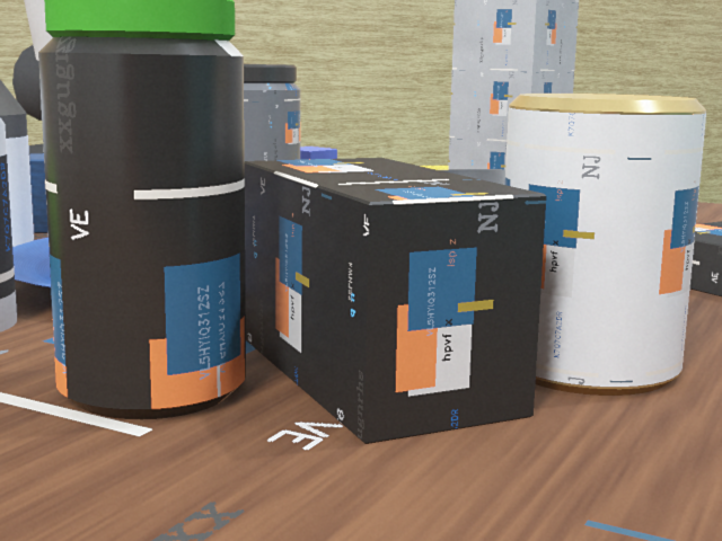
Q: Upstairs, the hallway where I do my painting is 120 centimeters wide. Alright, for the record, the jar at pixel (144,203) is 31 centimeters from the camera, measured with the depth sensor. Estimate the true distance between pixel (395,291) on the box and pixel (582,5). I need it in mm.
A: about 3401 millimetres
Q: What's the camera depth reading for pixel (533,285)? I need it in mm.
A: about 328 millimetres
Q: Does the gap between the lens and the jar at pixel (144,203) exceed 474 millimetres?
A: nope
